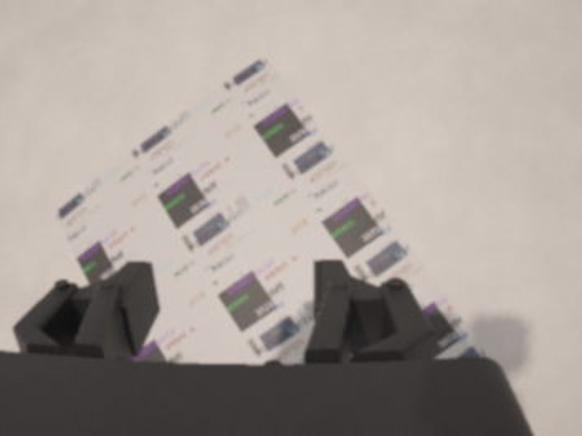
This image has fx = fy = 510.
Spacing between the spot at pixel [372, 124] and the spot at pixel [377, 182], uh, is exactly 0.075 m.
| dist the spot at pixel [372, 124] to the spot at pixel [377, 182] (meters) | 0.075 |
